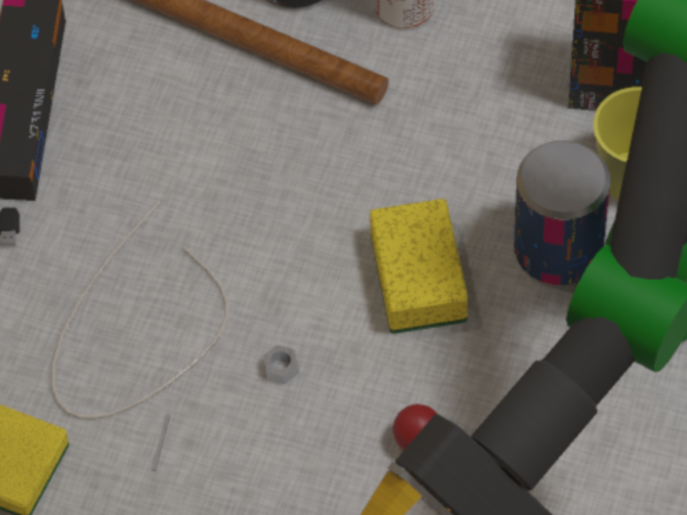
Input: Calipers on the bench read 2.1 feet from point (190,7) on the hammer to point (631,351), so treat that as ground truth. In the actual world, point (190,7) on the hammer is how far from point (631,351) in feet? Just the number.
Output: 2.1
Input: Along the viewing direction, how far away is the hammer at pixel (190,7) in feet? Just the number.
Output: 8.1
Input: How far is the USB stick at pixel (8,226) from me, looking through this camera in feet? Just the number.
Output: 7.8
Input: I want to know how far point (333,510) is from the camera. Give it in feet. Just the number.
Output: 7.4
